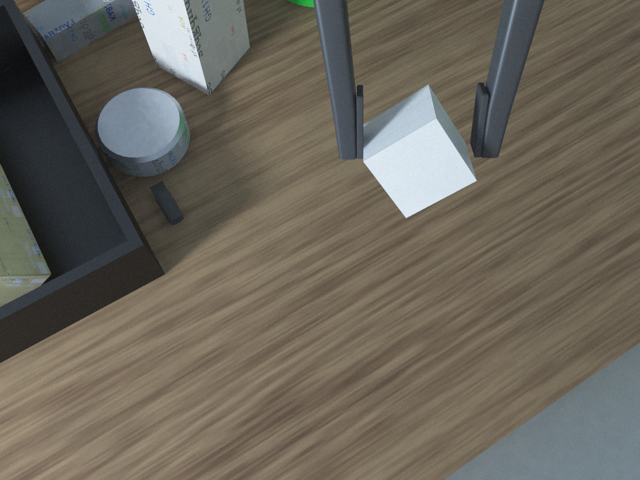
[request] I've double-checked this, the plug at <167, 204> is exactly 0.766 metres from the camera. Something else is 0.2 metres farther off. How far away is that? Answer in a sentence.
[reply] That would be 0.966 metres.
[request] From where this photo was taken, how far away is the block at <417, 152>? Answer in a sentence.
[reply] The camera is 0.283 metres from the block at <417, 152>.
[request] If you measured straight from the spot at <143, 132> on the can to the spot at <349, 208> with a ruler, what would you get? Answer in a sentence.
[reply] I get 0.287 metres.
